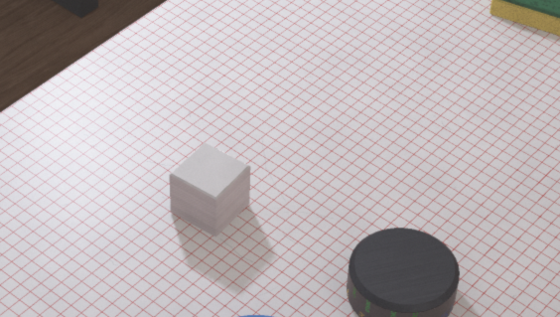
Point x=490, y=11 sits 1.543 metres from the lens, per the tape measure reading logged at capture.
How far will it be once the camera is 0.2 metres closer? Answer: 1.343 metres
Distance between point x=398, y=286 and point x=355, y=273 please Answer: 0.039 metres
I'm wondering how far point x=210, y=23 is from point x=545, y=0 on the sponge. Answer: 0.367 metres
